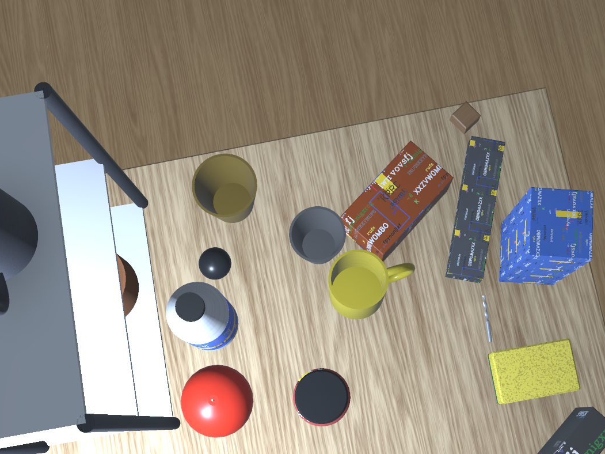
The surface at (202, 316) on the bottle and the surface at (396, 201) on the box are 27.2 centimetres apart.
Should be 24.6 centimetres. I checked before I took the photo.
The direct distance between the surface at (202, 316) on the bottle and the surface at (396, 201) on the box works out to 24.6 centimetres.
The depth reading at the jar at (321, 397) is 100.2 centimetres.
